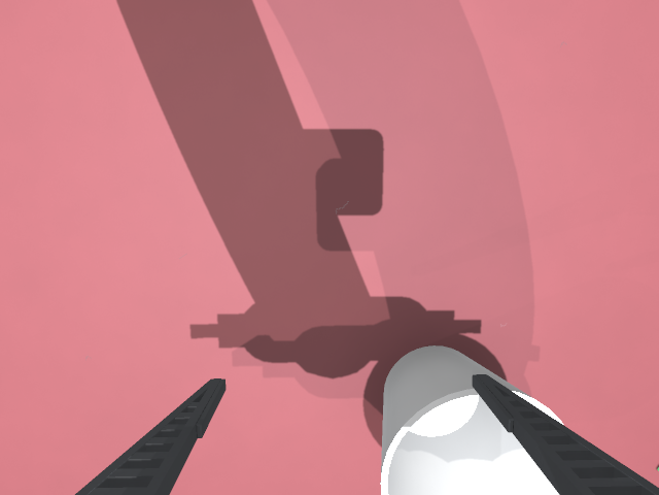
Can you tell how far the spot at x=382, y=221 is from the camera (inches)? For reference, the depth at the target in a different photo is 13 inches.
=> 9.3 inches
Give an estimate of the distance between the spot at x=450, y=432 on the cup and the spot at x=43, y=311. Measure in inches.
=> 10.2 inches
